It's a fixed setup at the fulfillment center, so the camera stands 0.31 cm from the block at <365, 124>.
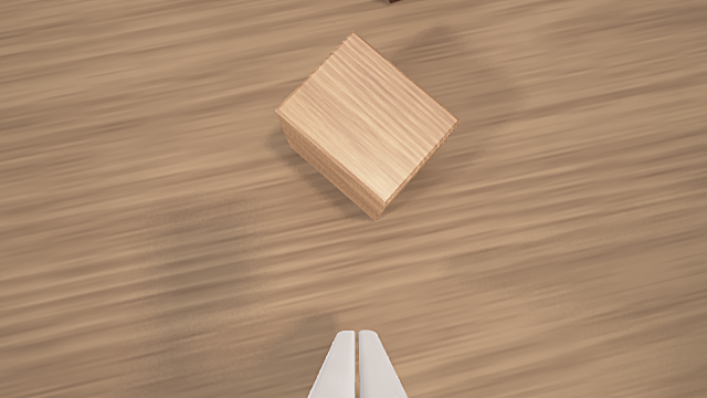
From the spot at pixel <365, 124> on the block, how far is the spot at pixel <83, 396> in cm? 14.3 cm
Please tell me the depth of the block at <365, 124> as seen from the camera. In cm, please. I think there's been a mix-up: it looks like 13.1 cm, not 0.31 cm.
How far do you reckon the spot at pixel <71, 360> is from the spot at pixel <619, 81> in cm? 24.7 cm
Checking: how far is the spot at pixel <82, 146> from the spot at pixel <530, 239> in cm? 18.5 cm
